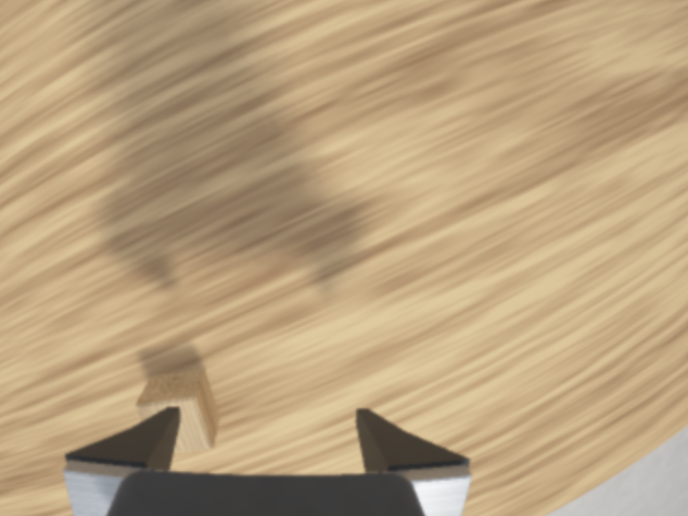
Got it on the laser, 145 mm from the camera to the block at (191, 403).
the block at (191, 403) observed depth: 145 mm
